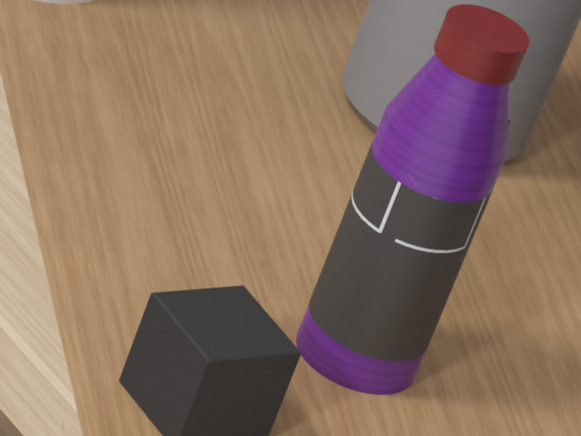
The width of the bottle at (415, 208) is 0.04 m.
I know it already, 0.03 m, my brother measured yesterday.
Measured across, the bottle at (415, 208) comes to 0.03 m.
